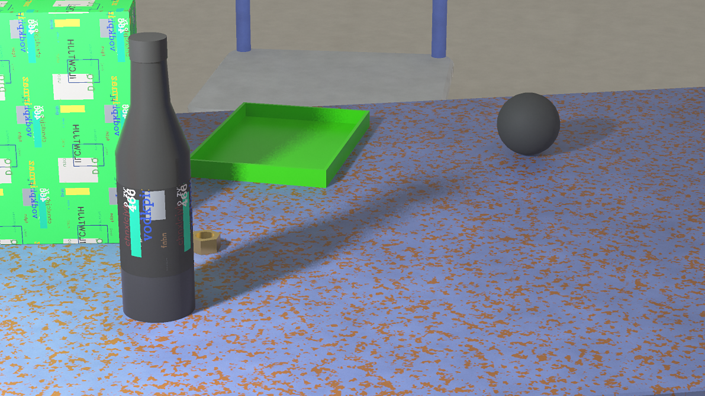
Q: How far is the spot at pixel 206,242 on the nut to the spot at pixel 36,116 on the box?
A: approx. 18.8 centimeters
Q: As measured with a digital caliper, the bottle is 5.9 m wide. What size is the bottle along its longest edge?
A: approx. 23.6 centimeters
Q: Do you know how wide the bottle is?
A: I think there's been a mix-up: it looks like 5.9 centimeters, not 5.9 m.
